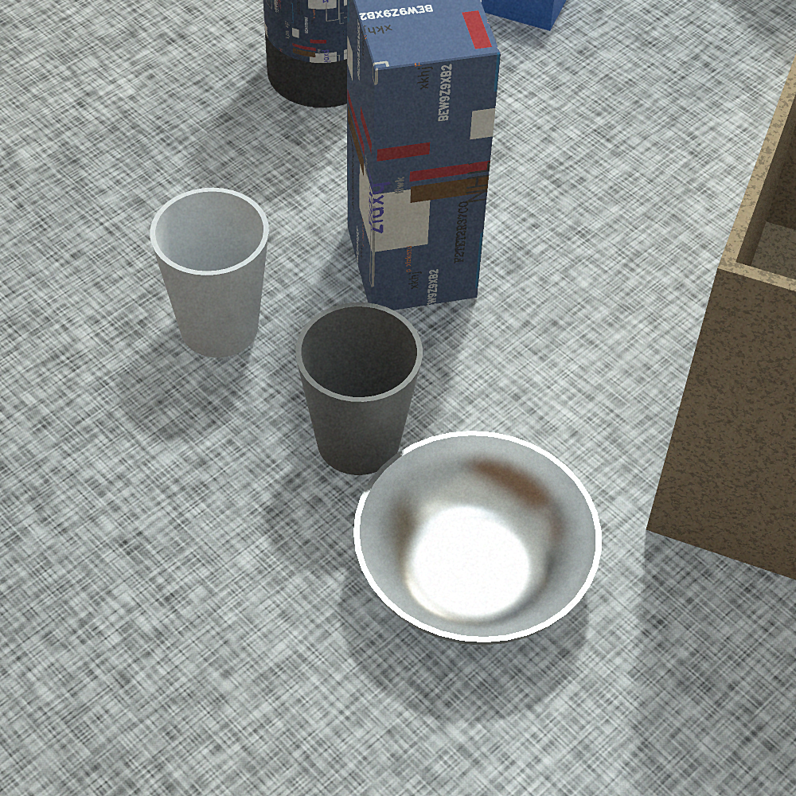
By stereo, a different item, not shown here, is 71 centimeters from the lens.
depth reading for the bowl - 89 centimeters.
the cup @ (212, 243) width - 6 centimeters.
